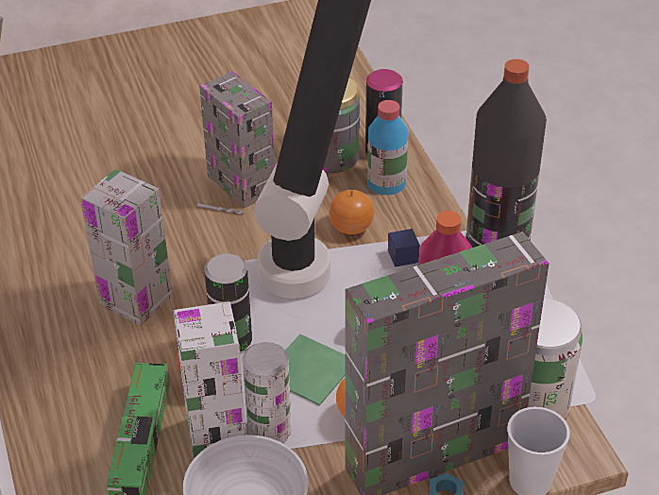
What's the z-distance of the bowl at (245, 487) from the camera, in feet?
About 5ft

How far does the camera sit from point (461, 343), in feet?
About 4.6ft

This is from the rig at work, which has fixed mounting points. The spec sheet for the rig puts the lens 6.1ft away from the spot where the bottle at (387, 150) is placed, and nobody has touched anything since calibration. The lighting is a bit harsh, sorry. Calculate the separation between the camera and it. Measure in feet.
6.1ft

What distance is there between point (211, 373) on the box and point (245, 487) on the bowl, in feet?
About 0.5ft

